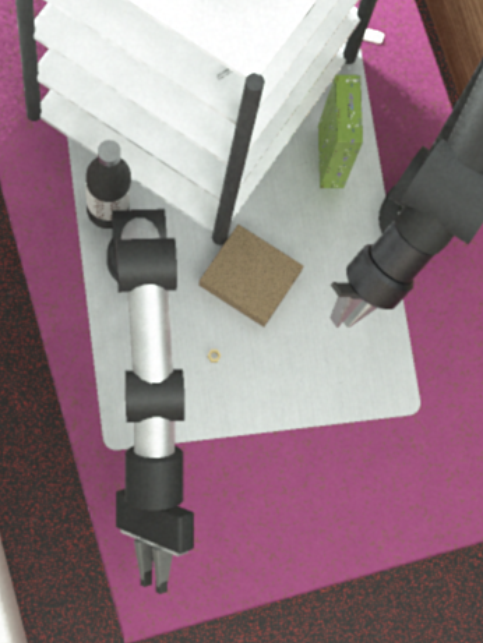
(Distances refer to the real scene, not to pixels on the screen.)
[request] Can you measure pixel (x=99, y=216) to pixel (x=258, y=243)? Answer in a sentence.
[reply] They're about 0.22 m apart.
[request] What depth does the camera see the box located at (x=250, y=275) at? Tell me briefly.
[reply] Somewhere near 2.4 m.
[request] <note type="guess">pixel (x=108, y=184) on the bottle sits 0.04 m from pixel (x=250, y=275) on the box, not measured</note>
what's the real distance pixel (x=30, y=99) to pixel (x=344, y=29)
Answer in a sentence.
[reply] It's about 0.44 m.
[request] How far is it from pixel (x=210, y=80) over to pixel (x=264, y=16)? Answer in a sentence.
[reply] I'd say 0.15 m.
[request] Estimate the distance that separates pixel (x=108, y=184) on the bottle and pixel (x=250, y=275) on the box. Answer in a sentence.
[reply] The distance is about 0.25 m.
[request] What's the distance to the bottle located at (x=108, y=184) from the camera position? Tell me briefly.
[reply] Approximately 2.28 m.
